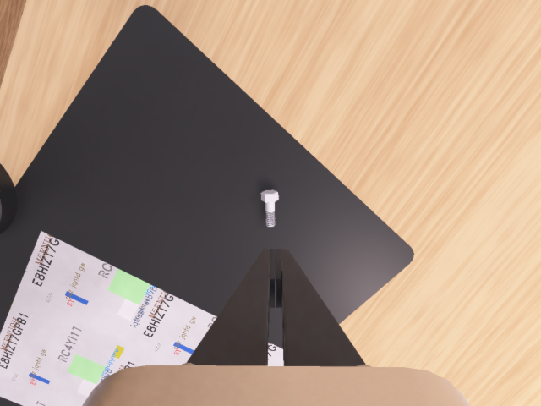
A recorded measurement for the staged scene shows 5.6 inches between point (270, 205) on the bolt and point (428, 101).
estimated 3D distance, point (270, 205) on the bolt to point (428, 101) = 5.6 inches
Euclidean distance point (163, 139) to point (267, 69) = 3.7 inches
